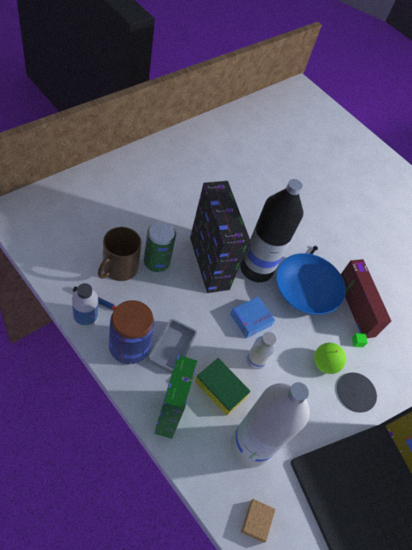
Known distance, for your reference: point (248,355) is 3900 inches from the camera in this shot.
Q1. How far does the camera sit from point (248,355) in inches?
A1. It looks closer to 45.8 inches, so I'd double-check that 3900 inches.

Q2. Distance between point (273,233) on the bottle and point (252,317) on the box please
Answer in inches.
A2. I get 8.1 inches.

